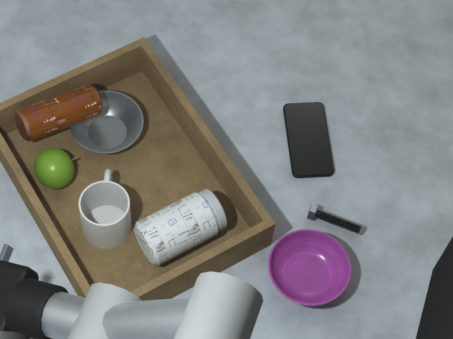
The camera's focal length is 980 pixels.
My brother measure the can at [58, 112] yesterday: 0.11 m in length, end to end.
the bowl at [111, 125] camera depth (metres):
1.28
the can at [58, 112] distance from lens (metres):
1.2
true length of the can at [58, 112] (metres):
0.11
